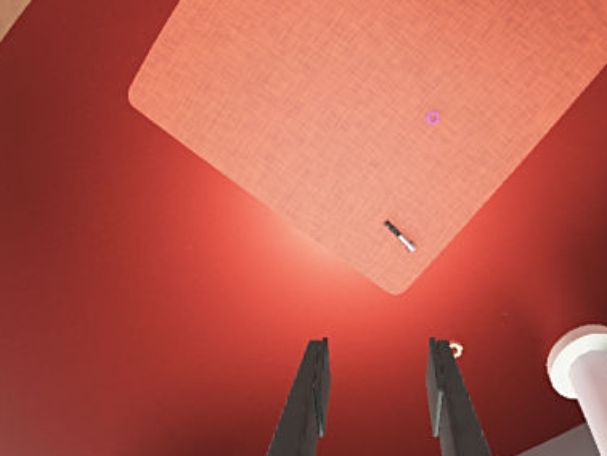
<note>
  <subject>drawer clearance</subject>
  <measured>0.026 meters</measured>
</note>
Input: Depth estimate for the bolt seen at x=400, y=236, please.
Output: 0.427 meters
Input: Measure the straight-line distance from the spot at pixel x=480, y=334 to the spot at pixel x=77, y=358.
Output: 0.514 meters
